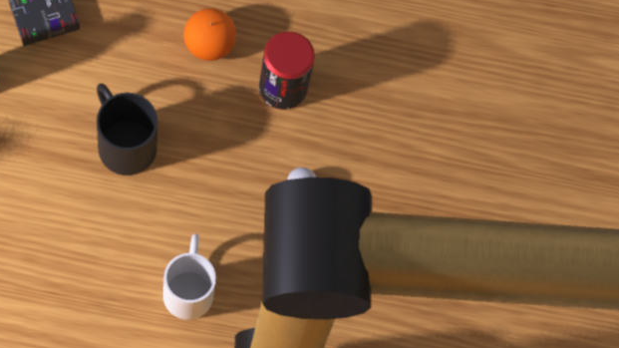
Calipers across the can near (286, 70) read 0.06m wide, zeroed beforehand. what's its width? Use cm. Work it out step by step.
Physical span: about 6.0 cm, as given
So the width is 6.0 cm.
